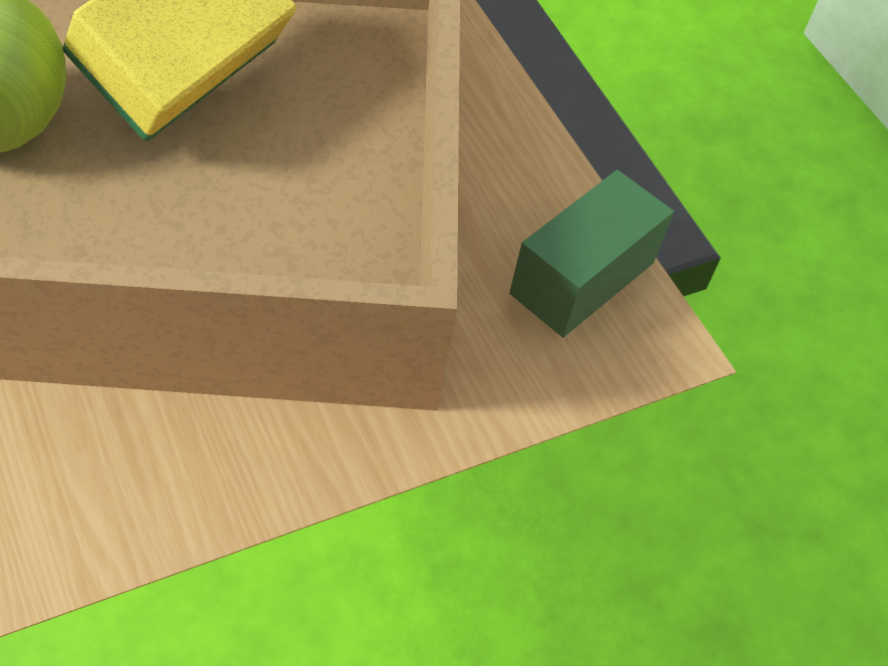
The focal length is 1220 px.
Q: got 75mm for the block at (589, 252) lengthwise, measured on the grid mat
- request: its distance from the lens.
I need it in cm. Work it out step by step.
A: Physical span ≈ 7.5 cm (given)
Edge pixels: (523, 305), (655, 197)
Apparent span = √((655 − 523)² + (305 − 197)²) = 171 px
Depth = focal length × physical span ÷ apparent span = 1220 × 7.5 ÷ 171 = 53.5 cm
